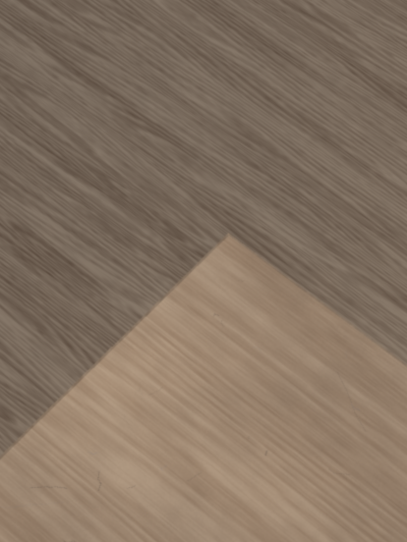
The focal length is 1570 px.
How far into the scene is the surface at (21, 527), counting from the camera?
Approximately 27.2in.
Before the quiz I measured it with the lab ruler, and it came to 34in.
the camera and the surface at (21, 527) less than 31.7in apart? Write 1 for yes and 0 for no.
0
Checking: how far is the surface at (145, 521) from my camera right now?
Approximately 34.1in.
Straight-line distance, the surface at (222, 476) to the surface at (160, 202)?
Approximately 56.6in.
